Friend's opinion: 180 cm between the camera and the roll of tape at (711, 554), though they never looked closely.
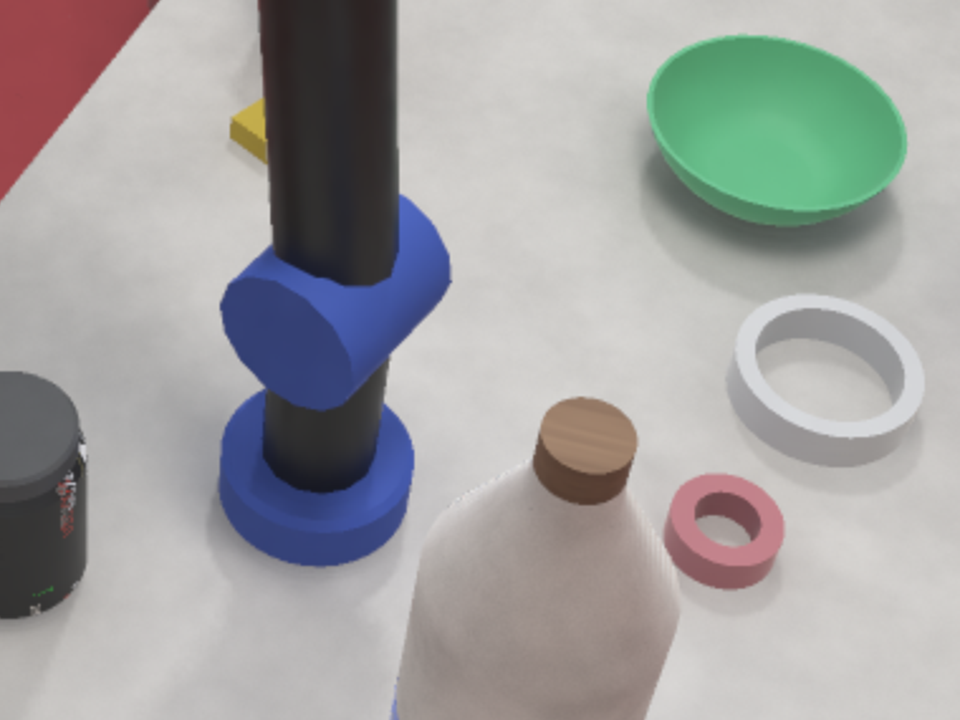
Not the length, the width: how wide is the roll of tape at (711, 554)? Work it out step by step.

Depth: about 96.4 cm
Edge pixels: (668, 513), (778, 550)
Apparent span = sqrt((778 - 668)^2 + (550 - 513)^2) = 116 px
Focal length: about 2030 px
Physical span = depth * apparent span / focal length = 96.4 * 116 / 2030 = 5.5 cm
